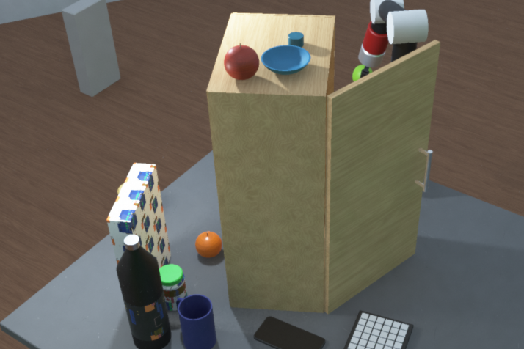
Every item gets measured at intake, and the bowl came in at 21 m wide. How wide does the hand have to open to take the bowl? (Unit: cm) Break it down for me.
21 m can't be right, so I'll go by the picture.
Depth ≈ 153.2 cm
Opposite edges: (261, 59), (310, 59)
Size in the image = 310 − 261 = 49 px
Focal length ≈ 790 px
Real size = depth × size in the image ÷ focal length = 153.2 × 49 ÷ 790 = 9.5 cm
